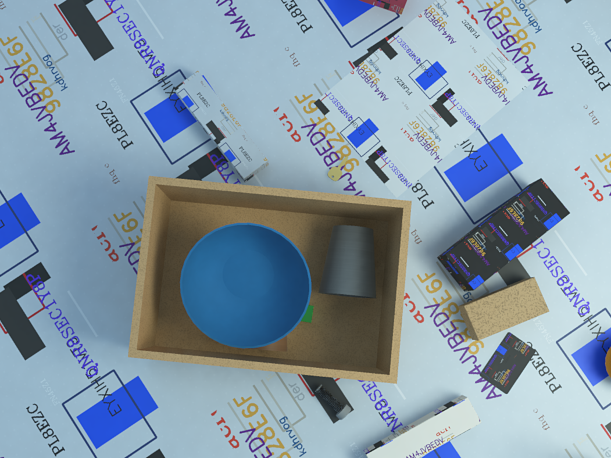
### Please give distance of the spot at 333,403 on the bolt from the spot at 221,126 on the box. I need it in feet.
Close to 1.6 feet.

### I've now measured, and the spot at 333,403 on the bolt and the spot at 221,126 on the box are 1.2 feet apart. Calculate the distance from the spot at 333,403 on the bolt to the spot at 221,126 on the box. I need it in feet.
It's 1.2 feet, as stated.

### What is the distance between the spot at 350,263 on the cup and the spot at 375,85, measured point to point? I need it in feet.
It comes to 0.8 feet.

